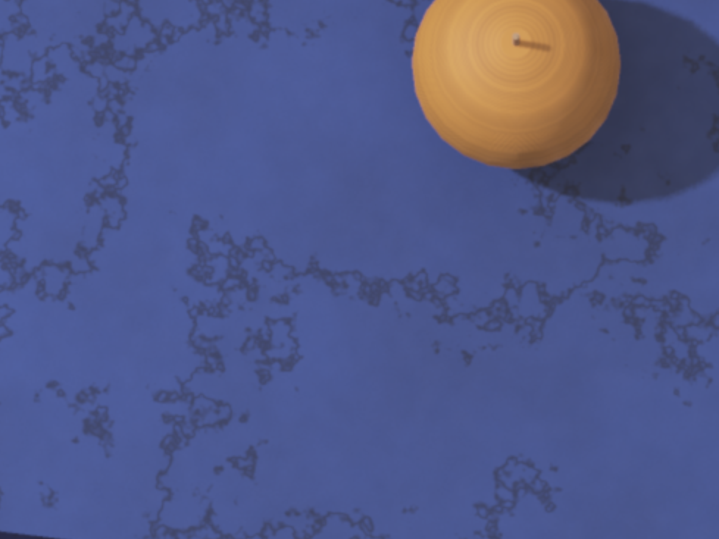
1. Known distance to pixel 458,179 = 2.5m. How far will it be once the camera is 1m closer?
That would be 1.5m.
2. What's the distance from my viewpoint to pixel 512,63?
The depth is 2.44m.
